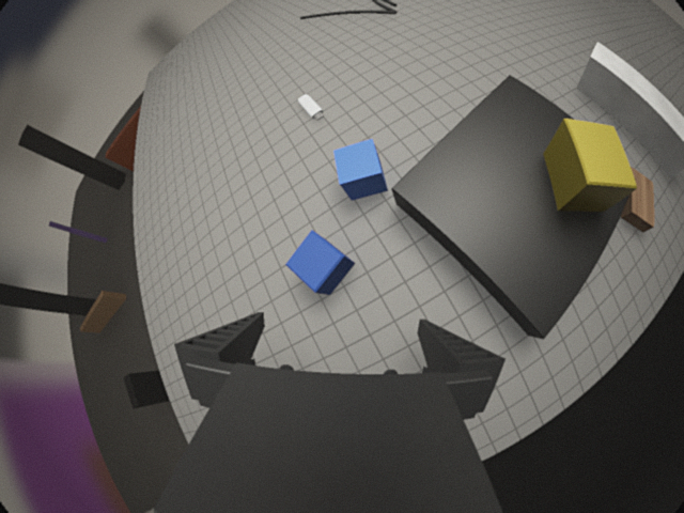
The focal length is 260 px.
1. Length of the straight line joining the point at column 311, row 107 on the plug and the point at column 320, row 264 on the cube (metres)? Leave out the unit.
0.17
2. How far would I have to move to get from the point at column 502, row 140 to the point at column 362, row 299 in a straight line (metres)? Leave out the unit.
0.16
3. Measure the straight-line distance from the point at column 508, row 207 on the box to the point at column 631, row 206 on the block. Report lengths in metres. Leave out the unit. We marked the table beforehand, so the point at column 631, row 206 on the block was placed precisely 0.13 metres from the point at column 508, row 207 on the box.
0.13
